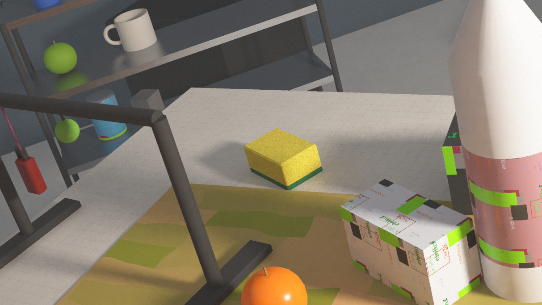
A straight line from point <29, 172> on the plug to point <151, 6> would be 70 in long.
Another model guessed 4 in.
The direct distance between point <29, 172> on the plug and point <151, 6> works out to 70 in.
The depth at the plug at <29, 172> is 40 in.
